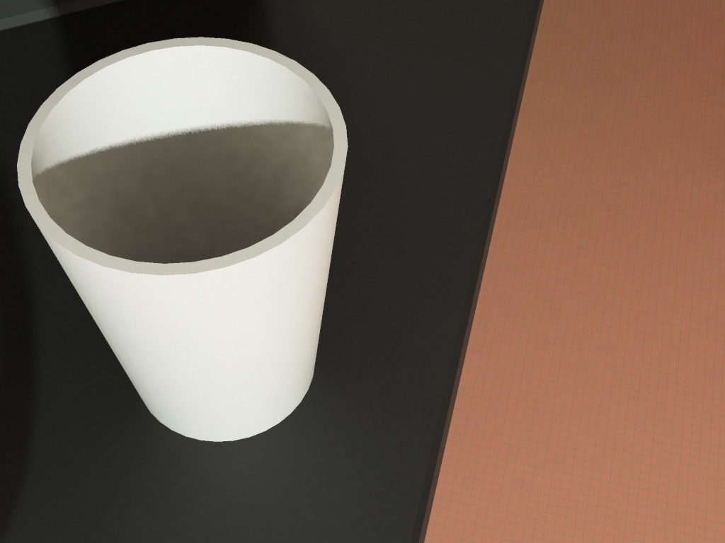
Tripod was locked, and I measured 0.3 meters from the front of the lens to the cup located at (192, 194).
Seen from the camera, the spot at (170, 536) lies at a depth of 0.28 meters.
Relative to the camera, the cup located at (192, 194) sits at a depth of 0.3 meters.
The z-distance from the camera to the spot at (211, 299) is 0.23 meters.
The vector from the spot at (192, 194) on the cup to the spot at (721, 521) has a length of 0.85 meters.
